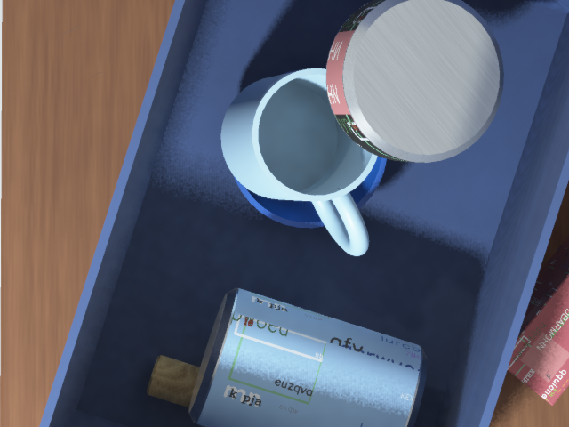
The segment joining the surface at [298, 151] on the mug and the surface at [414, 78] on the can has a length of 11.8 centimeters.
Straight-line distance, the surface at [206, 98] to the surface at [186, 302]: 11.3 centimeters.
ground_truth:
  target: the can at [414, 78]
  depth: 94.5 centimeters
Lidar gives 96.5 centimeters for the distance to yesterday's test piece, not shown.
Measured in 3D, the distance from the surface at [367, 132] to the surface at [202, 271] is 16.6 centimeters.
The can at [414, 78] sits 94.5 centimeters from the camera.
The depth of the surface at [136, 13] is 106.4 centimeters.
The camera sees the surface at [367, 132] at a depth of 94.2 centimeters.
